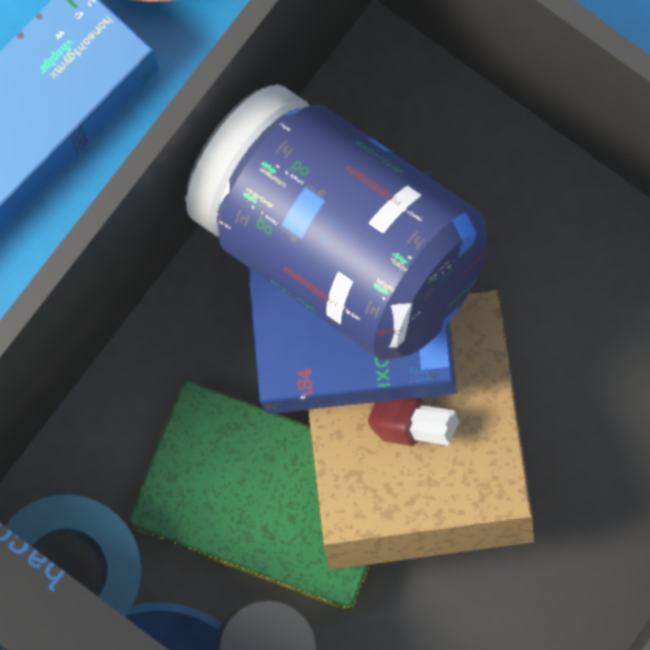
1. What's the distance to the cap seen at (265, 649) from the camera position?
Seen from the camera, the cap seen at (265, 649) lies at a depth of 1215 millimetres.
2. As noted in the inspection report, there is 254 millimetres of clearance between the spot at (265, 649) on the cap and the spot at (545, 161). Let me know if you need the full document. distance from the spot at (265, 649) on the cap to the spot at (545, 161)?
The Euclidean distance from the spot at (265, 649) on the cap to the spot at (545, 161) measures 254 millimetres.
